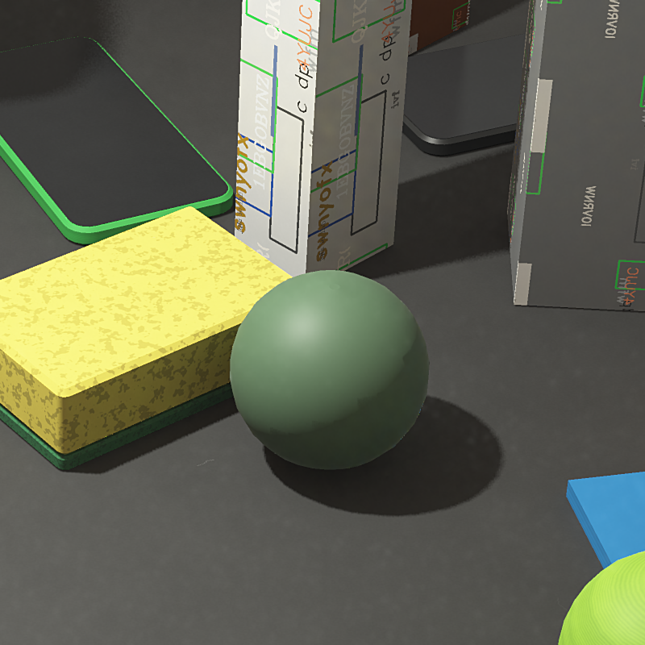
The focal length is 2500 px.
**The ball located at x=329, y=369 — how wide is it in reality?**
Around 65 mm.

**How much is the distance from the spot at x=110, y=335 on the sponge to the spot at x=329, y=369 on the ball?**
Around 87 mm.

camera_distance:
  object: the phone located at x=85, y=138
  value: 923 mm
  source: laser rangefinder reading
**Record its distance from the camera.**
923 mm.

